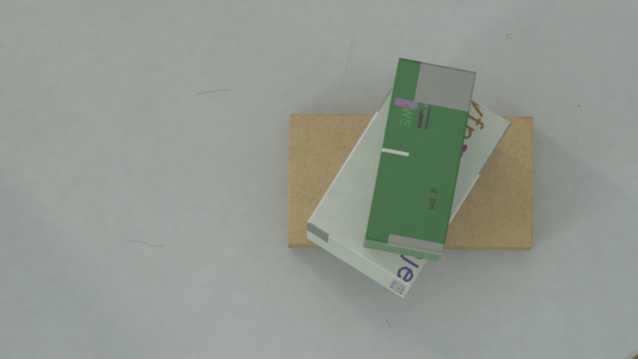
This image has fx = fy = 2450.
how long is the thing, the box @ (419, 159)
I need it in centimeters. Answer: Approx. 7.4 centimeters
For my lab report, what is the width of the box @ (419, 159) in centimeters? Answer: Approx. 2.9 centimeters
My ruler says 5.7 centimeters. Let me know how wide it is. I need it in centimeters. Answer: 5.7 centimeters
